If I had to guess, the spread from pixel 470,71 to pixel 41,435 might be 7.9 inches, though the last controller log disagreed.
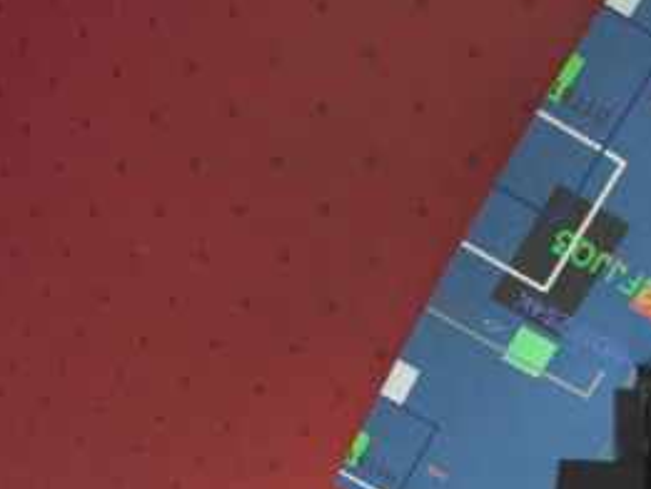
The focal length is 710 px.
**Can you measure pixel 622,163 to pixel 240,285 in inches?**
The vector from pixel 622,163 to pixel 240,285 has a length of 5.5 inches.

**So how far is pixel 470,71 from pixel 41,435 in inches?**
Taking depth into account, pixel 470,71 and pixel 41,435 are 9.9 inches apart.

